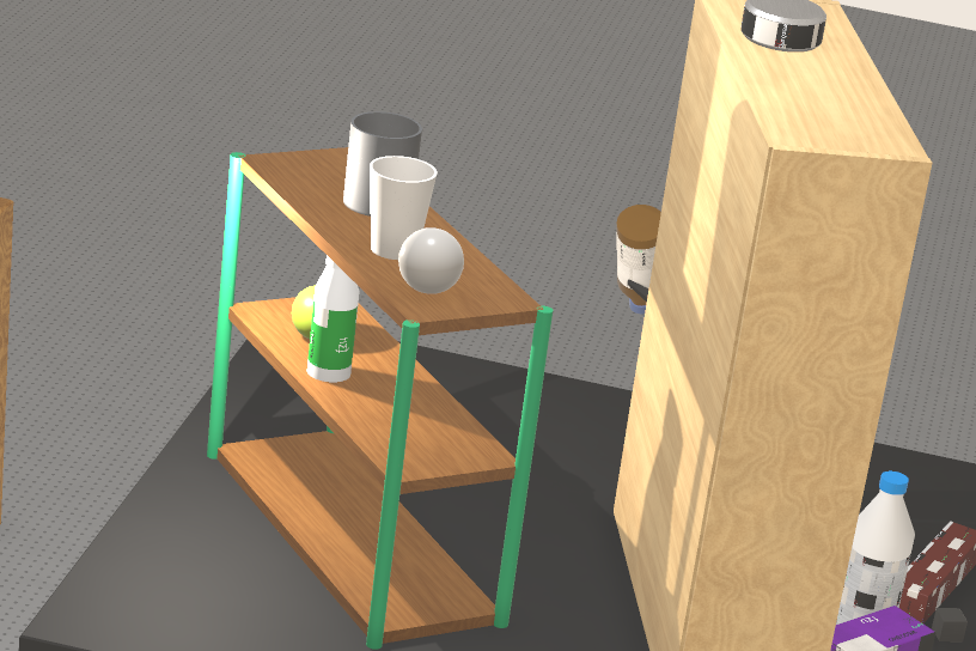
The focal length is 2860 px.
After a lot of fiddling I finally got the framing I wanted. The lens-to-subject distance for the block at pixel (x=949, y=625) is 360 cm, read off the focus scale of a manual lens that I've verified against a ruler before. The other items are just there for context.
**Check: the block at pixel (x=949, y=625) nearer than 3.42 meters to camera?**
Nope.

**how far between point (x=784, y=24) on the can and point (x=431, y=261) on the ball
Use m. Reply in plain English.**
It comes to 0.49 meters.

